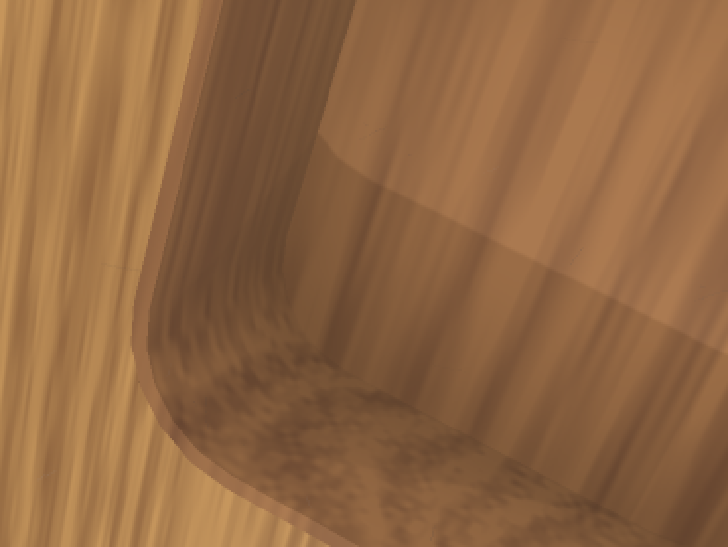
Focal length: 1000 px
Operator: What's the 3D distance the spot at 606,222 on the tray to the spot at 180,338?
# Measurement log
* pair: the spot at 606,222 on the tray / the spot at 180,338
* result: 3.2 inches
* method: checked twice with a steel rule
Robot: That's given as 3.2 inches.
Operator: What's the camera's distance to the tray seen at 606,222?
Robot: 7.3 inches from the camera.
